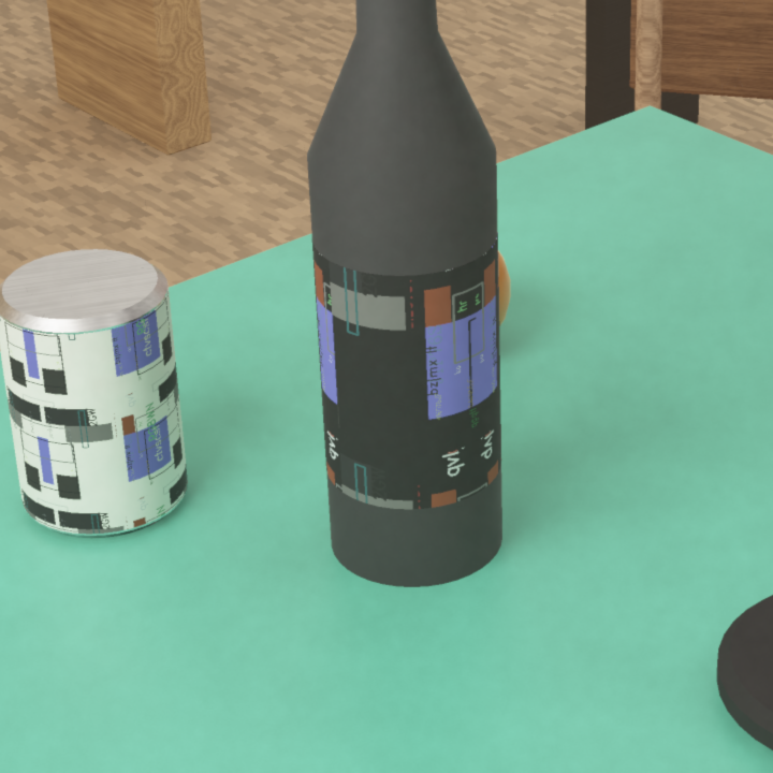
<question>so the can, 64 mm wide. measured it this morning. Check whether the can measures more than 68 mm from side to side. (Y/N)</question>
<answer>N</answer>
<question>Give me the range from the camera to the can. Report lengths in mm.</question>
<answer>832 mm</answer>
